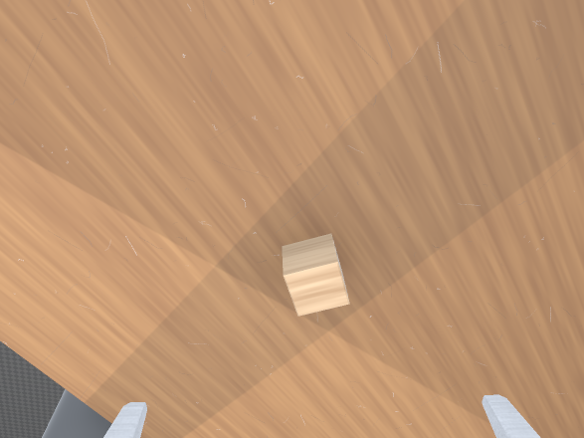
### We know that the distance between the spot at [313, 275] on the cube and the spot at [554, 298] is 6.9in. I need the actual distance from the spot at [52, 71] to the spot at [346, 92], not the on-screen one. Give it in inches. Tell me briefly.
Straight line: 5.7in.

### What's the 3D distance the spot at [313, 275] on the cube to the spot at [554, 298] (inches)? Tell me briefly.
I get 6.9in.

